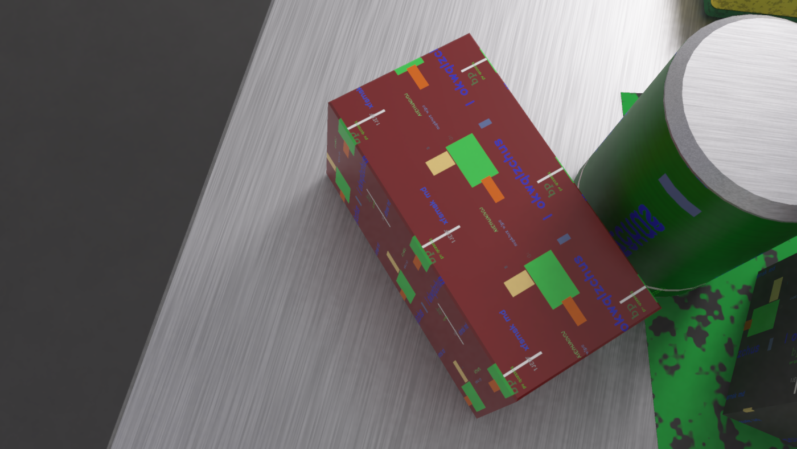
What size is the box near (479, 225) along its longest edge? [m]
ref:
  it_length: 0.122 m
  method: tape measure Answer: 0.122
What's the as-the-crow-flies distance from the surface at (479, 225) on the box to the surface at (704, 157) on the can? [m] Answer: 0.075
